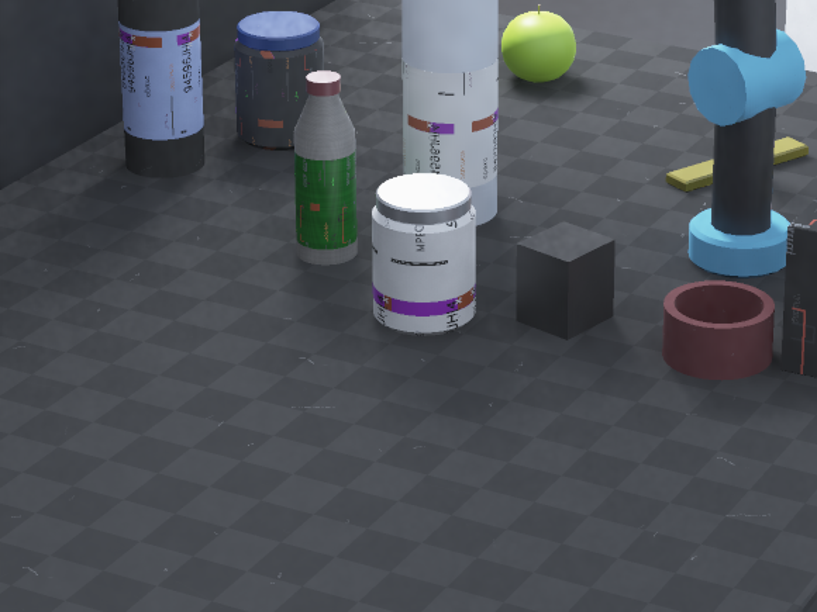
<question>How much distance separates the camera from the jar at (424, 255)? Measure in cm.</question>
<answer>about 238 cm</answer>
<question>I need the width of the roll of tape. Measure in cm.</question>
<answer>about 9 cm</answer>
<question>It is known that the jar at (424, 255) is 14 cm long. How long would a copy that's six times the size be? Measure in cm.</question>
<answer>84 cm</answer>
